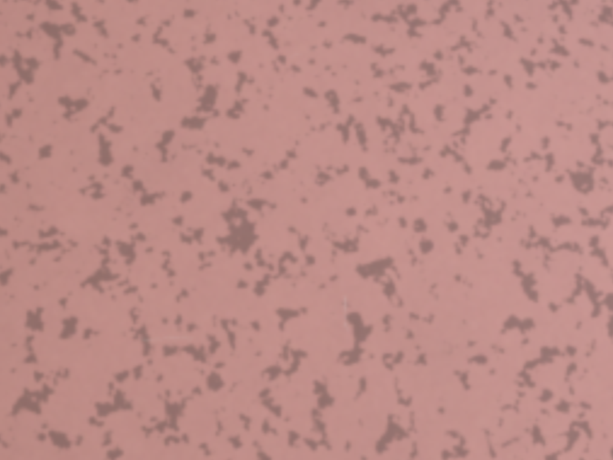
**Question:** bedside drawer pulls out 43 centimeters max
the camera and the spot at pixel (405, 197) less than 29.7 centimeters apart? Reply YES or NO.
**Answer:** NO

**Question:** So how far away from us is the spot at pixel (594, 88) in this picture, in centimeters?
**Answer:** 39.6 centimeters

